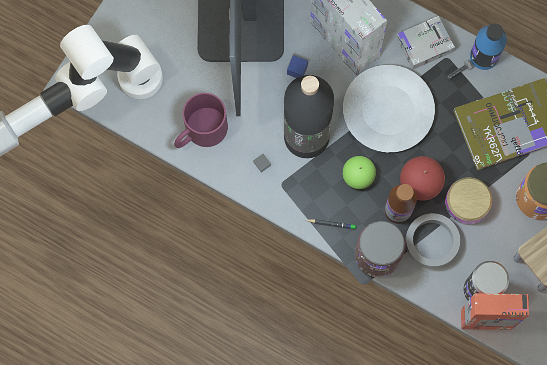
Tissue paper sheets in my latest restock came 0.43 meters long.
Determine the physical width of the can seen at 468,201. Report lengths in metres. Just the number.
0.08
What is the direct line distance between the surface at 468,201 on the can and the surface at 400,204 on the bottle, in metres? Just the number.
0.16
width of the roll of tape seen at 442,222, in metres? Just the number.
0.1
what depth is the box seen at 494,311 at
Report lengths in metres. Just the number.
2.21
